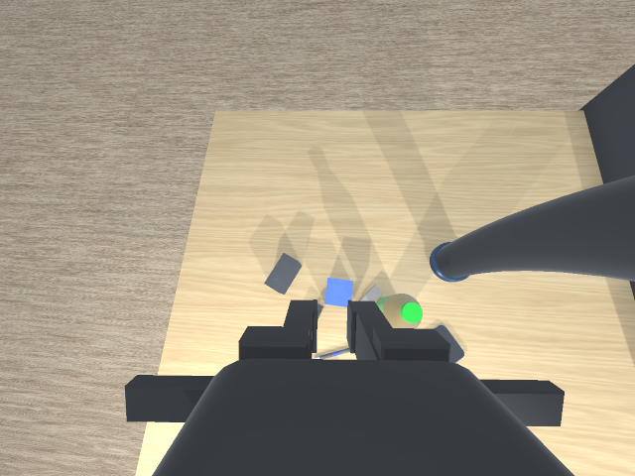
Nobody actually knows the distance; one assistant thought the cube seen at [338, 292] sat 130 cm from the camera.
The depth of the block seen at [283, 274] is 54 cm.
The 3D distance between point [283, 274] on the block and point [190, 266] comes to 25.7 cm.
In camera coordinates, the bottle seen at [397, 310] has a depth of 40.5 cm.
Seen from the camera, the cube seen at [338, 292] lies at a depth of 52.4 cm.
